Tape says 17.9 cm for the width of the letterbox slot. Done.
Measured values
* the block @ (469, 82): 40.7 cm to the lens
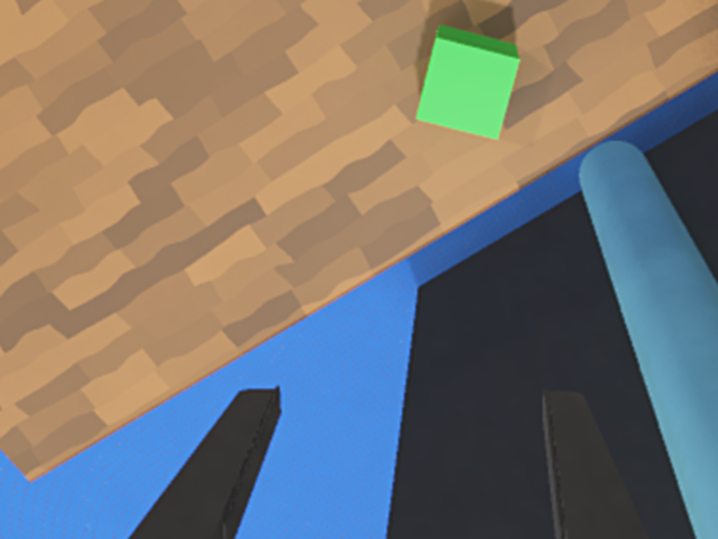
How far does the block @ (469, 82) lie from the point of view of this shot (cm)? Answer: You said it's 40.7 cm.
